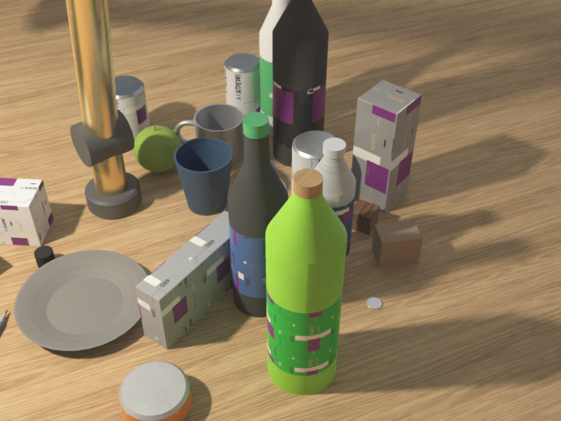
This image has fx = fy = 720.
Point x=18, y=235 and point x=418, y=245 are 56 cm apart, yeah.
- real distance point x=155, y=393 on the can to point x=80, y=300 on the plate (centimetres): 20.7
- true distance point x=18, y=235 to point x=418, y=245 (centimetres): 56
